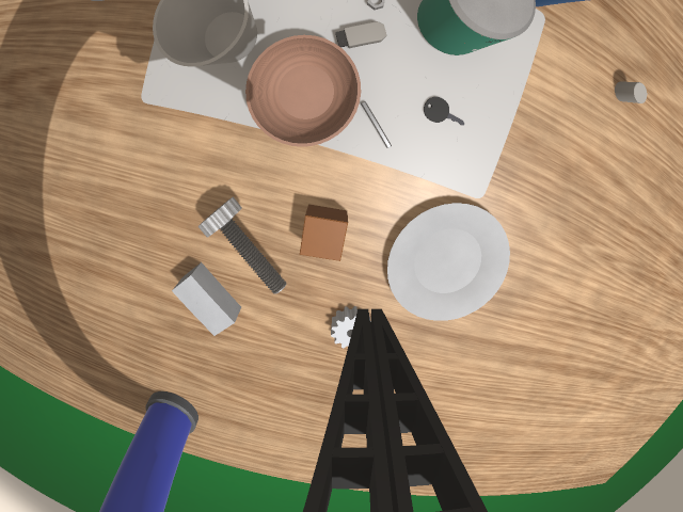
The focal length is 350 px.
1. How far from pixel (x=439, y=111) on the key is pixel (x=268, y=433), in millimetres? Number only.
526
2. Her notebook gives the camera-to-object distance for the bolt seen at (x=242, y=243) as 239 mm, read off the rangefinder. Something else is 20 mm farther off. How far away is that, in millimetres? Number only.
259
